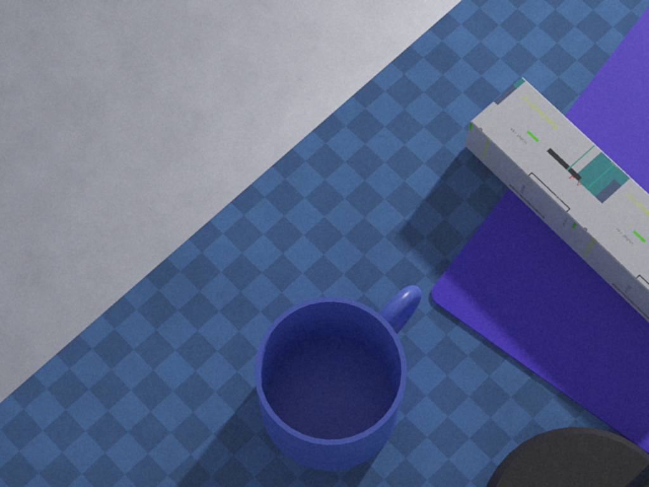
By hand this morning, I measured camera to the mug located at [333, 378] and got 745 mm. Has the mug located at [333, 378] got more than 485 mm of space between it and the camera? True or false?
True.
